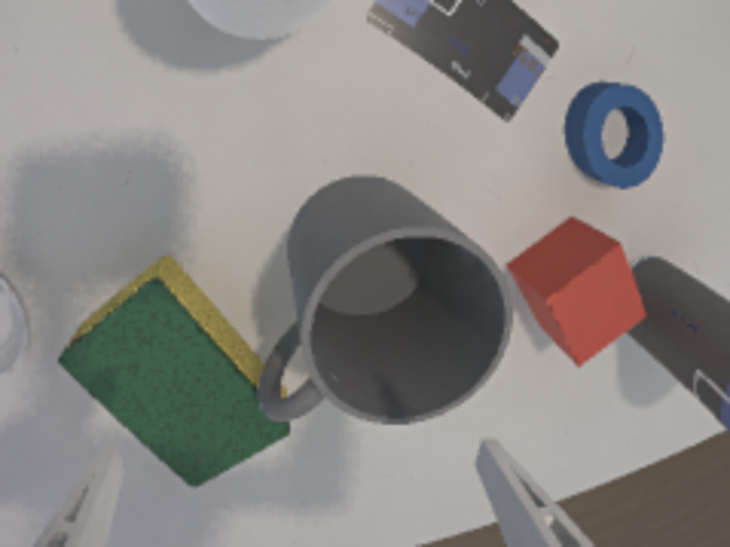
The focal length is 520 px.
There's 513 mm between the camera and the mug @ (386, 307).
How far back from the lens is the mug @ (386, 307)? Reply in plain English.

From what you told me, 513 mm.

